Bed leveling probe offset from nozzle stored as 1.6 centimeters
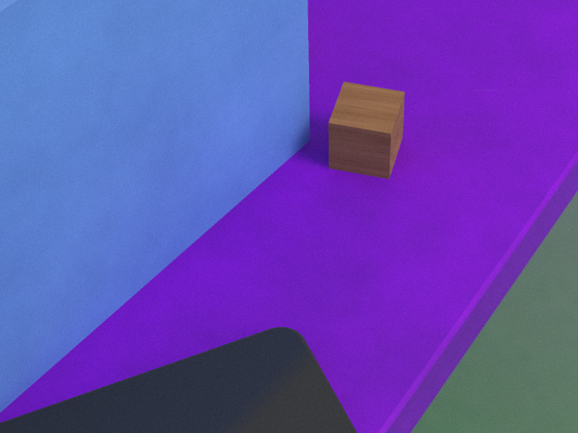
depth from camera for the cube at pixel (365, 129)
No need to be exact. About 63 centimeters.
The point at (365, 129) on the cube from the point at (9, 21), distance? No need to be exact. About 20 centimeters.
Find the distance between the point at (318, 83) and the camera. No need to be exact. About 69 centimeters.
